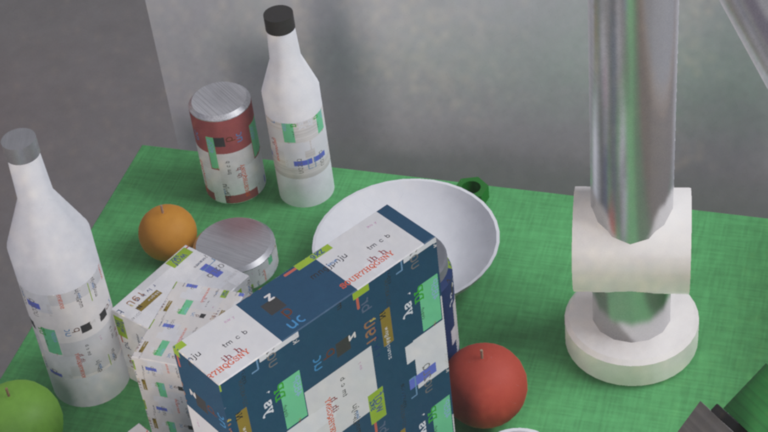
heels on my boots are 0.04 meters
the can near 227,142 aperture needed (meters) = 0.06
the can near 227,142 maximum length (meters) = 0.13
